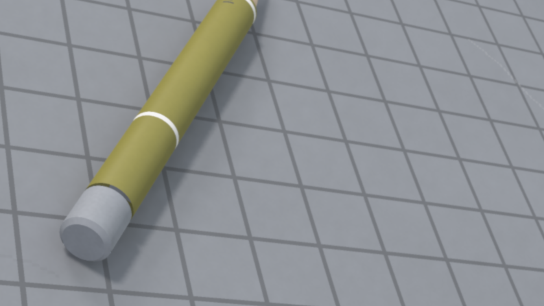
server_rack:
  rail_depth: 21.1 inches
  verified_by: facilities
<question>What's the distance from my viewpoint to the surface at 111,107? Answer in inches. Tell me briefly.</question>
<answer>Depth: 10.3 inches.</answer>
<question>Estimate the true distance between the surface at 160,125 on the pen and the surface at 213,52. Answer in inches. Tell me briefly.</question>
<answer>roughly 1.3 inches</answer>
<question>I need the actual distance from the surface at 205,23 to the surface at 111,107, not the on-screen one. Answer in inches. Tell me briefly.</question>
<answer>I'd say 1.4 inches.</answer>
